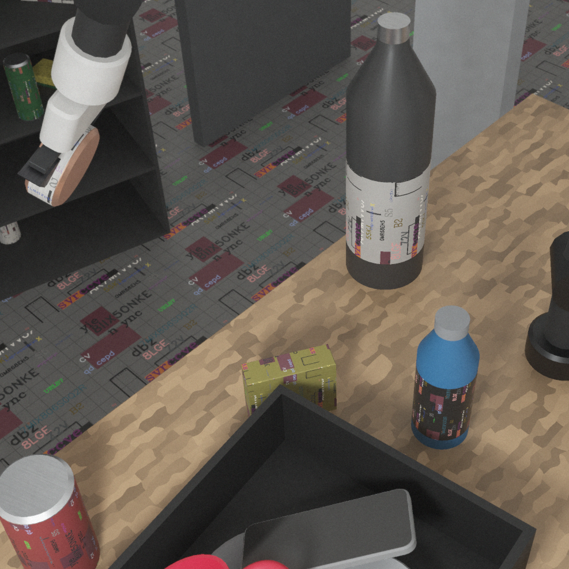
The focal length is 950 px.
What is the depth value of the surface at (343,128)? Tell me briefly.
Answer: The surface at (343,128) sits about 2579 mm away.
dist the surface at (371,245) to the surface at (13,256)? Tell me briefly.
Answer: Just about 1448 mm.
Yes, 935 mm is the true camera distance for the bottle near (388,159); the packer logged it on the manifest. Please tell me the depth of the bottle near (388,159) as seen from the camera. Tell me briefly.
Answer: It's 935 mm.
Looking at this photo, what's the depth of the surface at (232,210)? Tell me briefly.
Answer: The camera is 2362 mm from the surface at (232,210).
